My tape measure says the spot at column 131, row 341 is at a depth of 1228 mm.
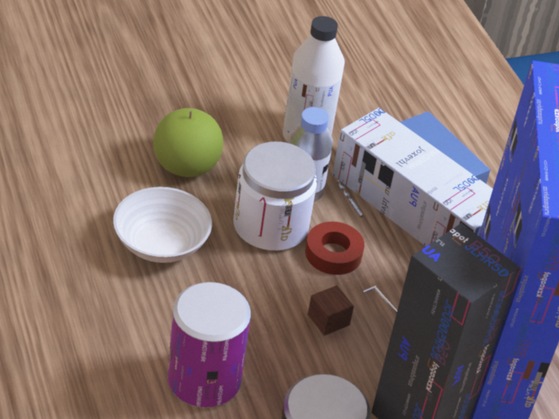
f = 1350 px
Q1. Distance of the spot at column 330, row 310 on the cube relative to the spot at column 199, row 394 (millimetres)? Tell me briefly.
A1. Straight line: 155 mm.

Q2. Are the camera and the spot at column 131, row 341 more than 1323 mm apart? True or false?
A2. false

